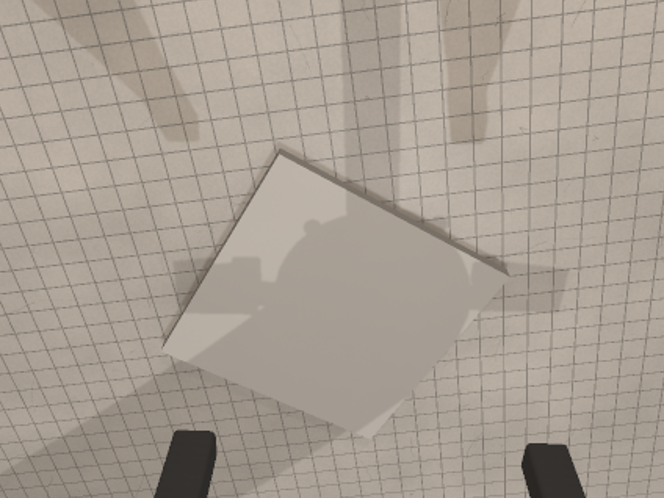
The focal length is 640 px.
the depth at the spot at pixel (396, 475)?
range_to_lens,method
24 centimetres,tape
24 centimetres.
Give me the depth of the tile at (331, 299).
19.3 centimetres.
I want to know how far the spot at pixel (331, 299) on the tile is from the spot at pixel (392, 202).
3.5 centimetres.
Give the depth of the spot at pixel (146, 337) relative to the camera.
20.5 centimetres.
